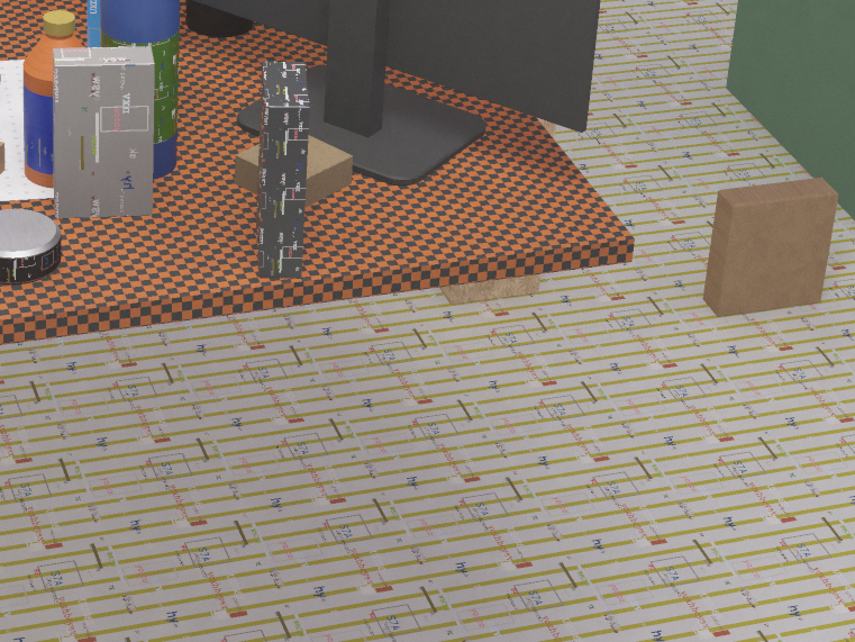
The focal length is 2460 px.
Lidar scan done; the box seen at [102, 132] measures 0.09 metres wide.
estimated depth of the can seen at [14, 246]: 2.15 metres.
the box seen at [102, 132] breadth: 0.09 metres.
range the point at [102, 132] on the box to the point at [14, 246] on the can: 0.14 metres.
